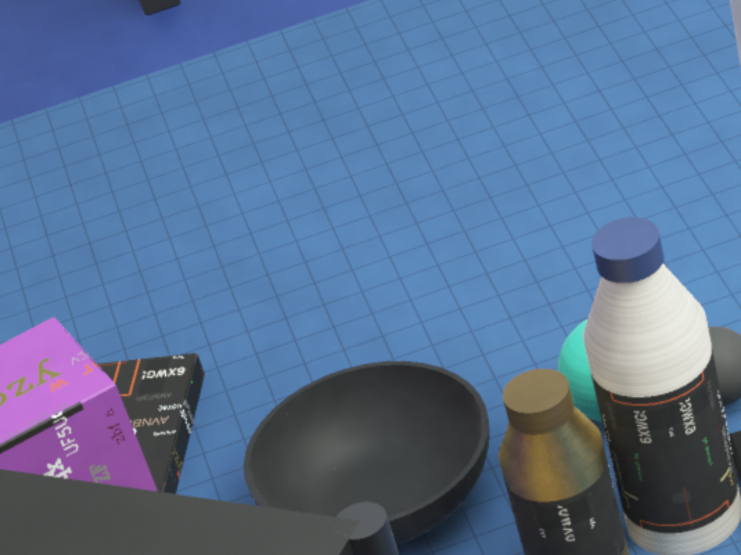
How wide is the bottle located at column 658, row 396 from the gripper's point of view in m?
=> Looks like 0.054 metres.
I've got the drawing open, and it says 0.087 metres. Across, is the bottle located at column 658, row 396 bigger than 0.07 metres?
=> yep
